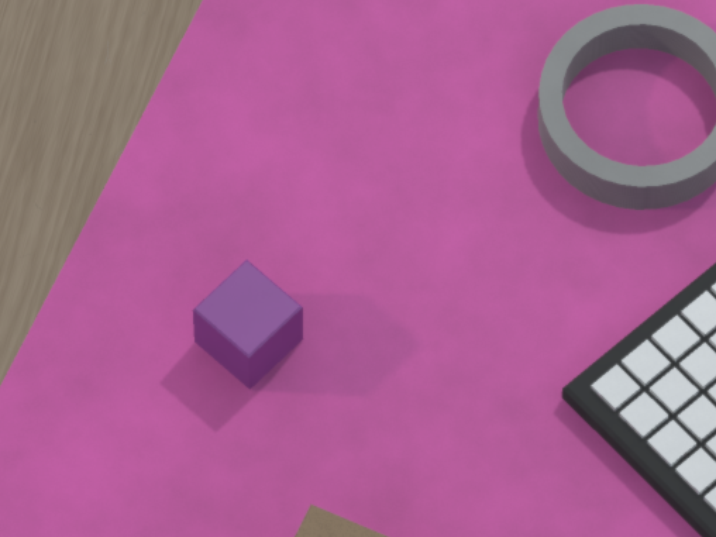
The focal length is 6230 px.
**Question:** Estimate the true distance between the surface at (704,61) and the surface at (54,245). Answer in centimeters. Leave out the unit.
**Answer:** 104

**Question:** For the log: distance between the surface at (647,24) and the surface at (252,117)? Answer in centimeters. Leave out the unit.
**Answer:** 19

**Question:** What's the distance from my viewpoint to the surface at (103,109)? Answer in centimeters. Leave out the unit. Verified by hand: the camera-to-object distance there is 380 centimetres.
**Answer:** 380

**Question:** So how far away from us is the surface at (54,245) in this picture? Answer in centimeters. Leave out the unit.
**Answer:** 376

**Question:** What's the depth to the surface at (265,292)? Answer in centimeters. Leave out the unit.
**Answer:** 275

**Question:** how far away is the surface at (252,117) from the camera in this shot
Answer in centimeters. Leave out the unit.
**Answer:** 283

